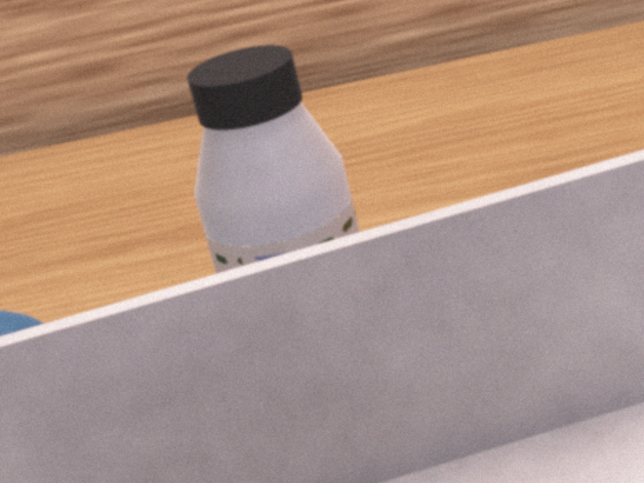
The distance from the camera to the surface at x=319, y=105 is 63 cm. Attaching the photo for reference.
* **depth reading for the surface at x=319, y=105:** 63 cm
